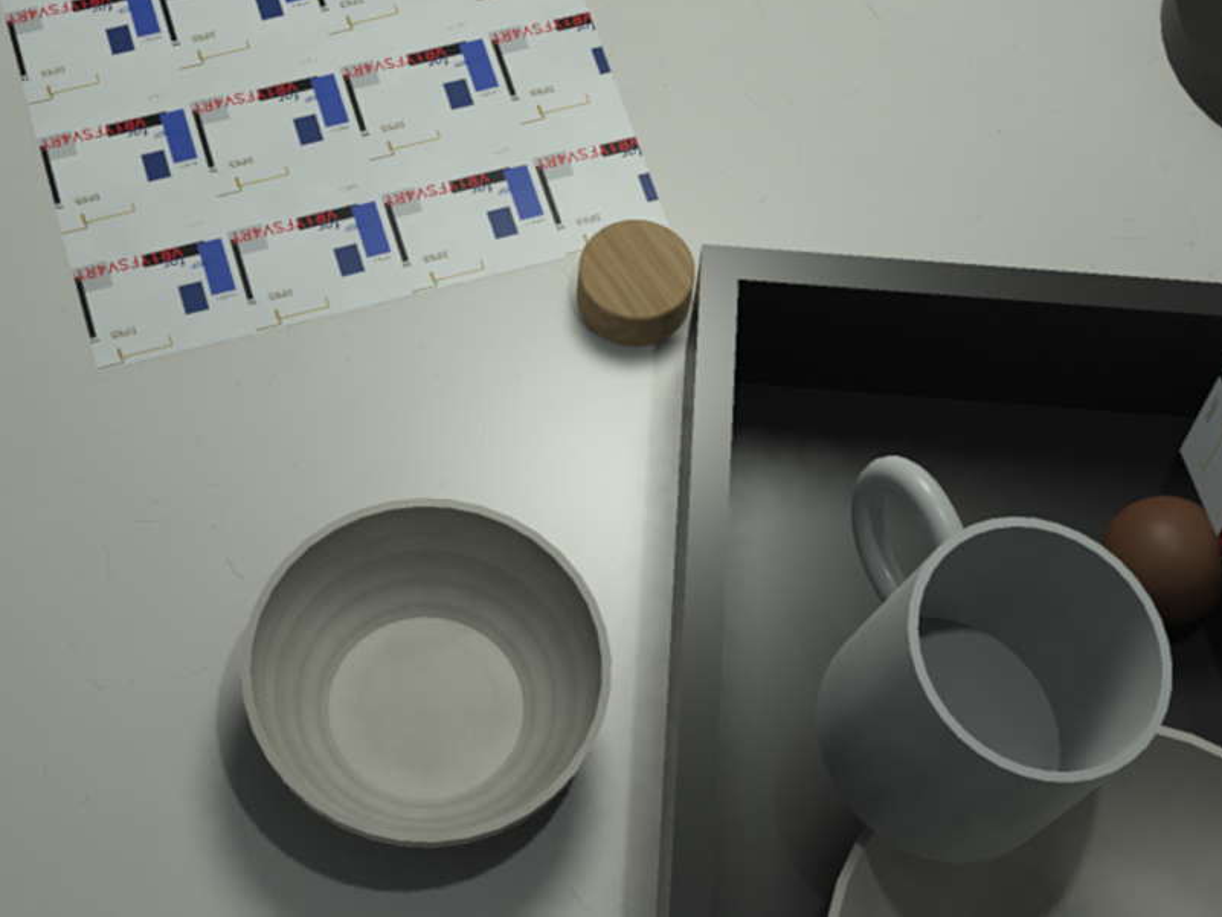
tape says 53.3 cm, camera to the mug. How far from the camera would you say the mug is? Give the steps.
Distance ~ 53.3 cm (given)
No estimate is needed, so the answer is 53.3 cm.
